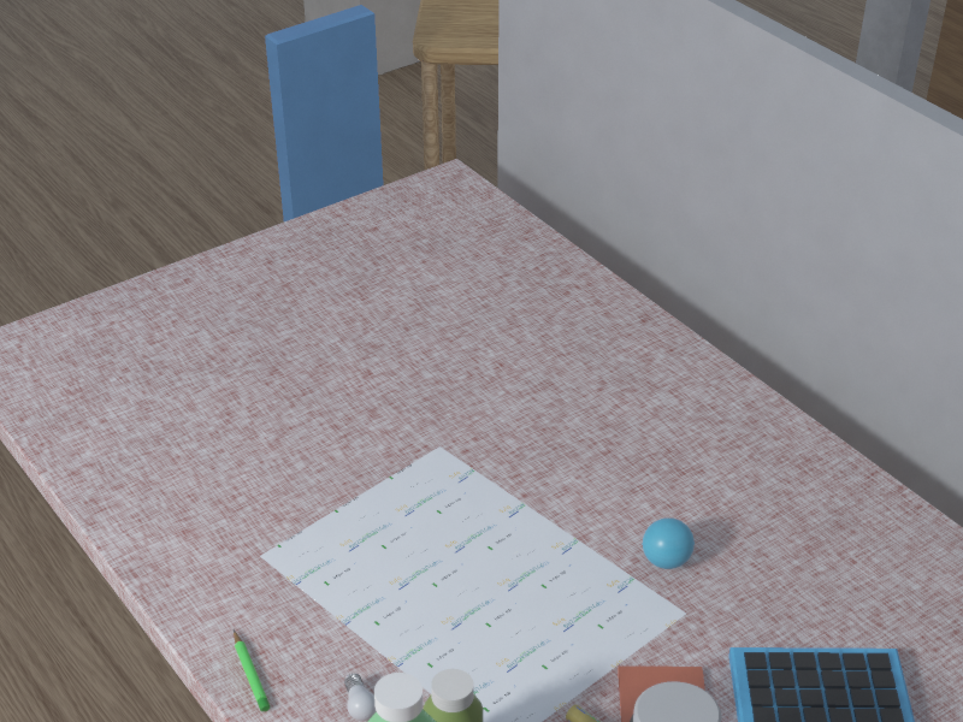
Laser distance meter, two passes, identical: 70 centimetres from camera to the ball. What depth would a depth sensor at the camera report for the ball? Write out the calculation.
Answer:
Distance from the camera ≈ 70.0 cm (given)
Answer: 70.0 cm
